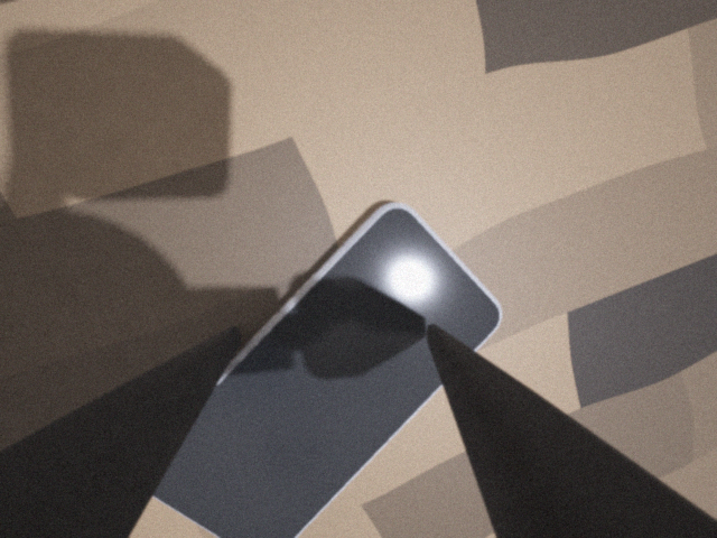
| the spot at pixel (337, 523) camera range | 13.6 centimeters |
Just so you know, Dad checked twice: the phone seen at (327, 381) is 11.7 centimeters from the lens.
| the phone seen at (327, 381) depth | 11.7 centimeters |
